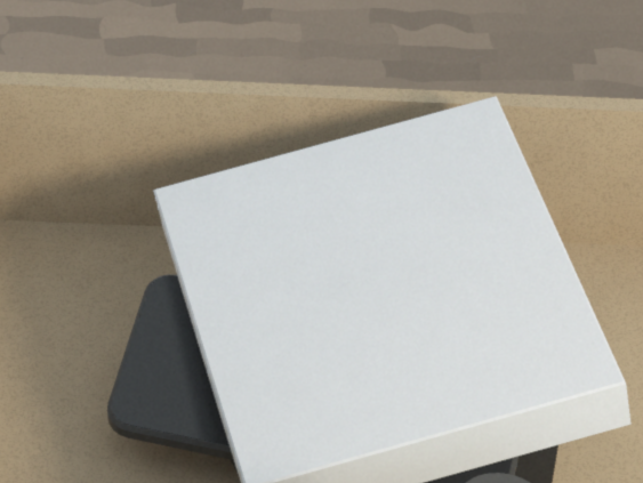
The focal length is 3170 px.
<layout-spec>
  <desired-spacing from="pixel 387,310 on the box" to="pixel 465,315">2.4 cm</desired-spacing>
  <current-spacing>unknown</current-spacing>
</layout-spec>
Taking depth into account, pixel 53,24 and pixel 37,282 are 149.3 cm apart.
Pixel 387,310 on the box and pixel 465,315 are 3.1 cm apart.
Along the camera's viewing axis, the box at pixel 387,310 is 120.8 cm out.
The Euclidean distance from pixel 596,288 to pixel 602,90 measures 144.6 cm.
